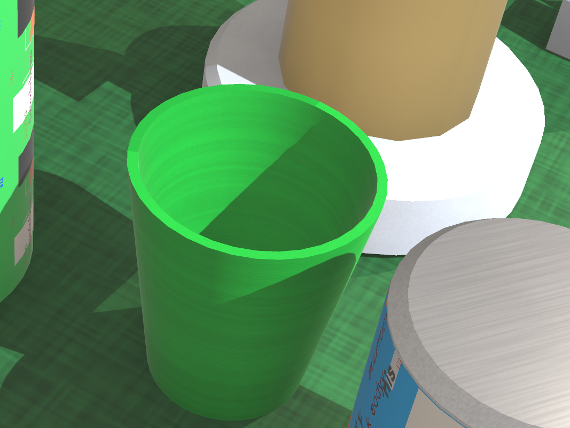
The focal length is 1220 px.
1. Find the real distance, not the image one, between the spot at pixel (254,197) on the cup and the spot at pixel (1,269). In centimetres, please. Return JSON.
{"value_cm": 8.3}
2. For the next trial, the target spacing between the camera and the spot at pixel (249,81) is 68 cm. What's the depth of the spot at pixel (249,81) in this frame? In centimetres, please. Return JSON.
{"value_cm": 45.7}
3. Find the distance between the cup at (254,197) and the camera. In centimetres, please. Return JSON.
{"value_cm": 39.4}
